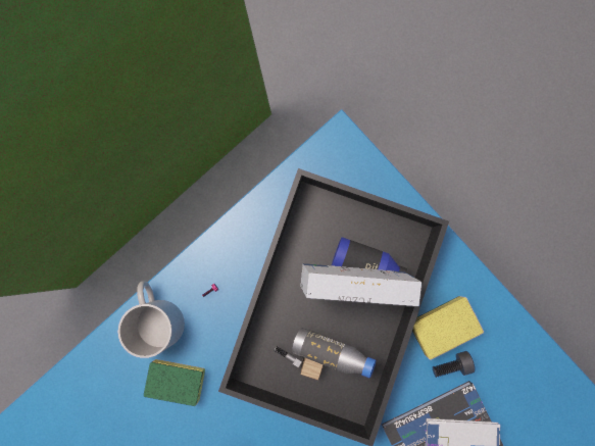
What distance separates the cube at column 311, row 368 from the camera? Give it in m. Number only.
0.885
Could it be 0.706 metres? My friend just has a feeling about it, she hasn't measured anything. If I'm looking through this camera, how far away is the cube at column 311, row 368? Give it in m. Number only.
0.885
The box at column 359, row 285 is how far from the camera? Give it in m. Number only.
0.773
